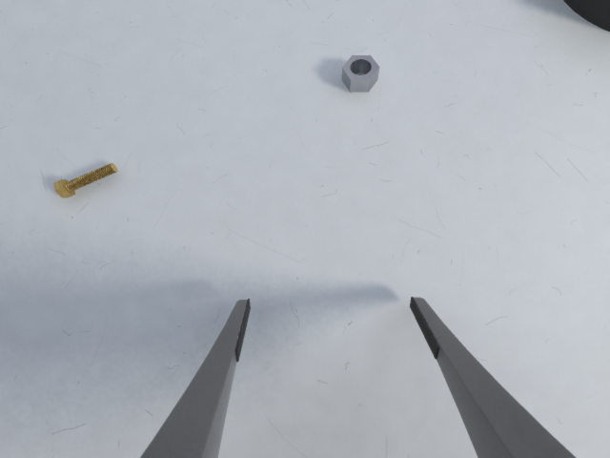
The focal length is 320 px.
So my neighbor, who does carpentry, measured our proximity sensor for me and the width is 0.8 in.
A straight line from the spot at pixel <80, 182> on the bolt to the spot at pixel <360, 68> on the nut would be 5.9 in long.
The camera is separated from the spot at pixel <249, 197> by 5.8 in.
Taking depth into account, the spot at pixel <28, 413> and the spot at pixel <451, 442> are 6.1 in apart.
